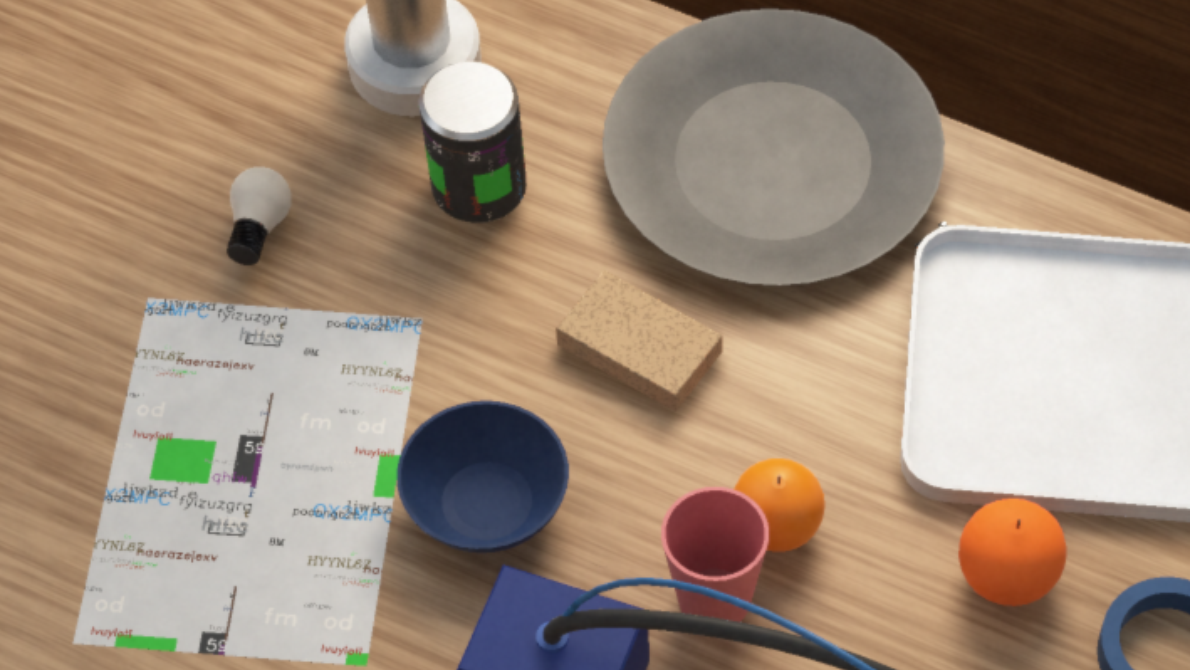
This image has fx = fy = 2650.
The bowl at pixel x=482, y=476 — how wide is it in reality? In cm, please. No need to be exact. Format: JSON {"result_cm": 12}
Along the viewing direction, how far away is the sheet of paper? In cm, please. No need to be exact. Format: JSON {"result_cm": 195}
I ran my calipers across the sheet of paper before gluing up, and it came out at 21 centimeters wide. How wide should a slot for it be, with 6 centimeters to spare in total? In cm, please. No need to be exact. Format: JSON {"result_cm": 27}
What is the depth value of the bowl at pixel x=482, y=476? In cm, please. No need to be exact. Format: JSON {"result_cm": 195}
